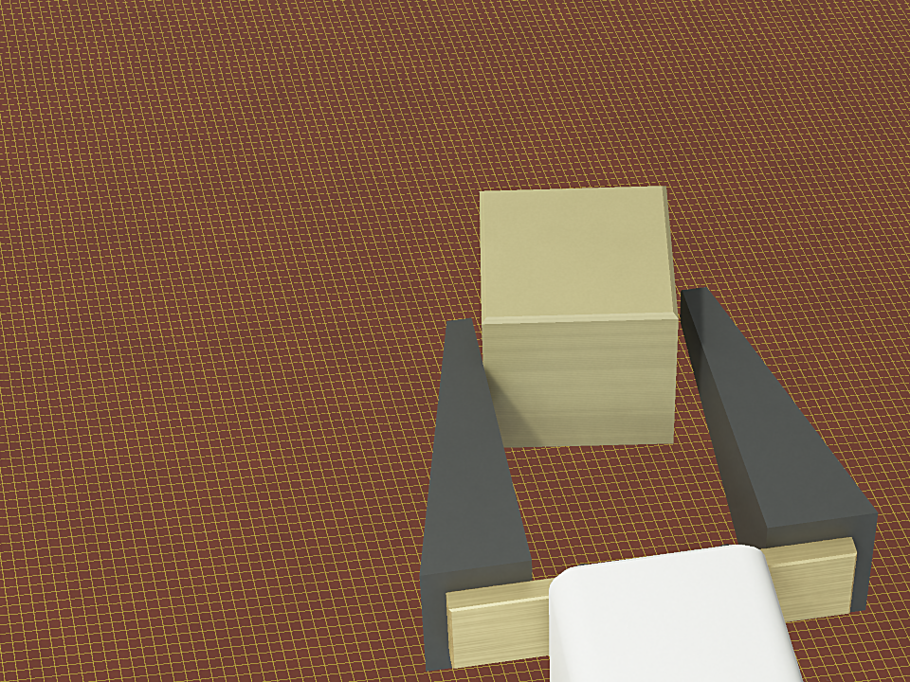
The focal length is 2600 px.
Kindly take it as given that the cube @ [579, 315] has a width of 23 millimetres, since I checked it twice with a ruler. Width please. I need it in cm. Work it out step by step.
Actual size = 2.3 cm (your figure)
There's nothing to calculate: the width is 2.3 cm.
